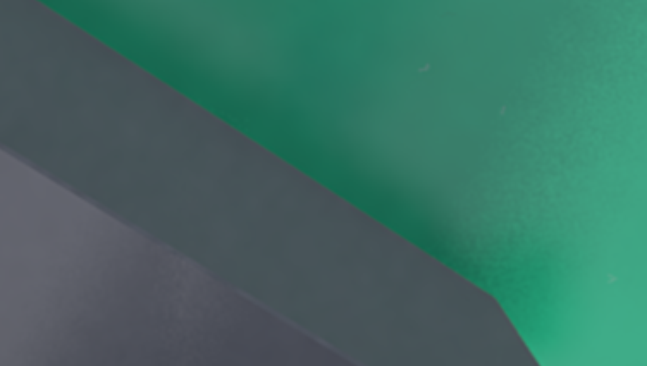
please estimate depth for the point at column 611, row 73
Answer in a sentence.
I'd estimate 12.4 centimetres.
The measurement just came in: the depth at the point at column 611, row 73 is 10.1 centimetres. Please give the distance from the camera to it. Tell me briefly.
10.1 centimetres, going by the figure you gave.
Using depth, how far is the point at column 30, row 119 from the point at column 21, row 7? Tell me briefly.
3.4 centimetres
